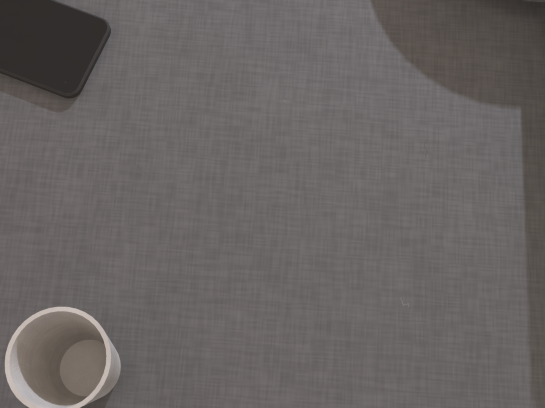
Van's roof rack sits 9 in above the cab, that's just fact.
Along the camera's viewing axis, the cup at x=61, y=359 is 23 in out.
